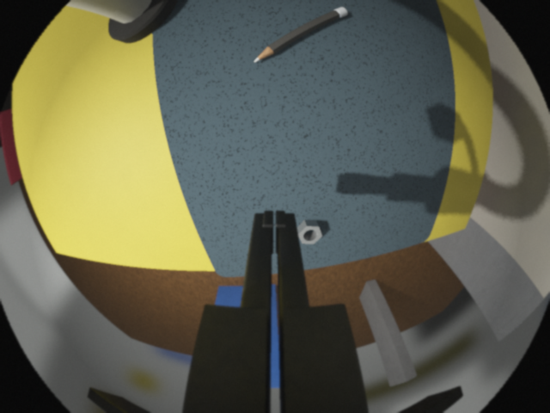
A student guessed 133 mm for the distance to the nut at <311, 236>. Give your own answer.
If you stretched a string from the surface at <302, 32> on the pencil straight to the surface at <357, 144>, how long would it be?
About 127 mm

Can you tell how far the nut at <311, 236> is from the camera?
About 217 mm

